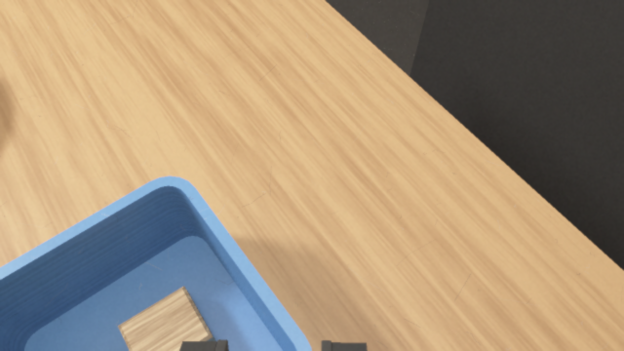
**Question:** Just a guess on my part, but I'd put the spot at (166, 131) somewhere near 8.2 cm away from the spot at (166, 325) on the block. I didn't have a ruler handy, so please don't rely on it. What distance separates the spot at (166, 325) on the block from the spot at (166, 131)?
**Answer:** 11.2 cm

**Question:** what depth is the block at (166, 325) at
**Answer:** 18.8 cm

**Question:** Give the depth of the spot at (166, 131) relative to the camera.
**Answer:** 26 cm

